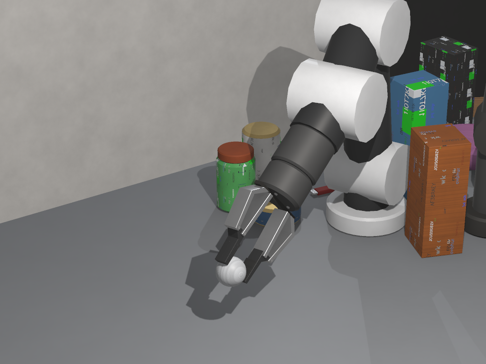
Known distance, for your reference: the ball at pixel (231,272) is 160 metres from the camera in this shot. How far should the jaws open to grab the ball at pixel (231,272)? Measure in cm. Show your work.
160 metres can't be right, so I'll go by the picture.
Depth ~ 167.4 cm
Edges: (217, 278), (245, 266)
Size in the image = sqrt((245 - 217)**2 + (278 - 266)**2) = 30 px
Focal length ~ 1210 px
Physical size = depth * size in the image / focal length = 167.4 * 30 / 1210 = 4.2 cm
